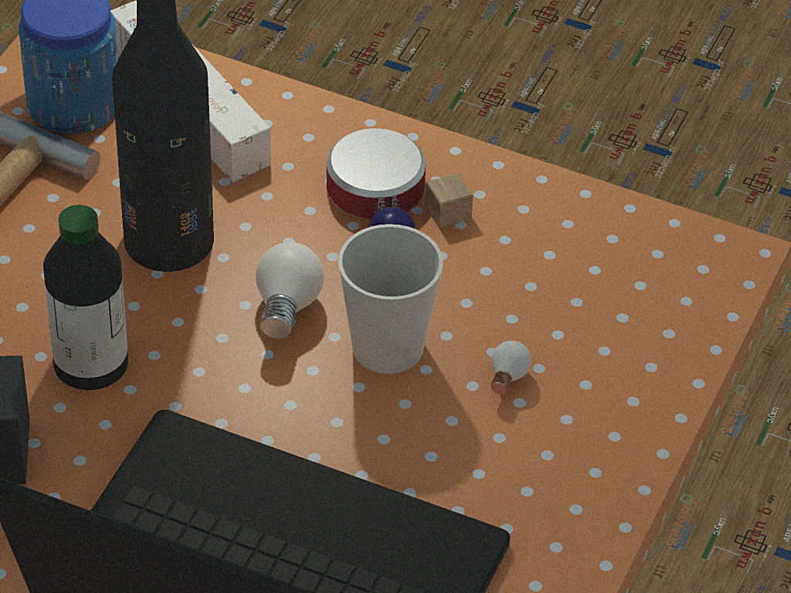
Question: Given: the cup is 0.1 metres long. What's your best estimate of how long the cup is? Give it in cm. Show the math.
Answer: Actual span = 10.0 cm, as given
No estimate is needed, so the answer is 10.0 cm.
